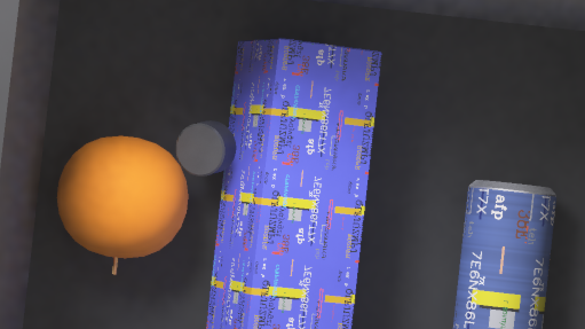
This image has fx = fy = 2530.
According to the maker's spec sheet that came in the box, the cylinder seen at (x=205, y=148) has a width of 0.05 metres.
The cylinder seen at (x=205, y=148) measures 0.05 metres across.
